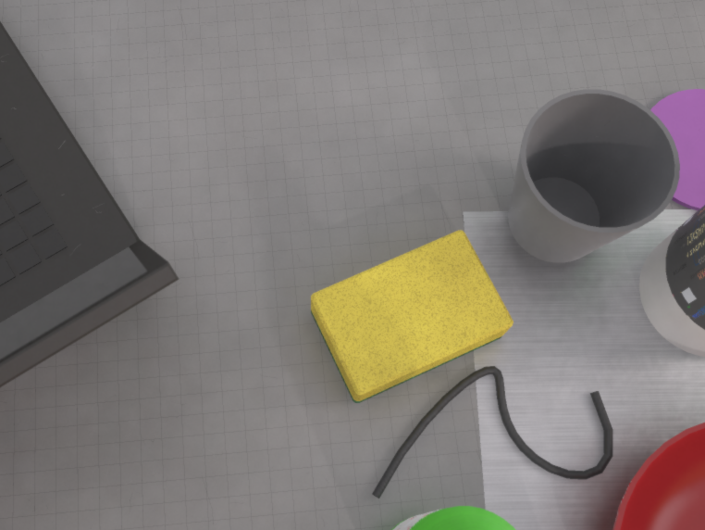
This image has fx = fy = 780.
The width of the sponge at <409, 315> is 7.2 cm.
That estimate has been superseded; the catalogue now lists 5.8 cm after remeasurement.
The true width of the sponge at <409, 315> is 5.8 cm.
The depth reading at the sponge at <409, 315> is 38.5 cm.
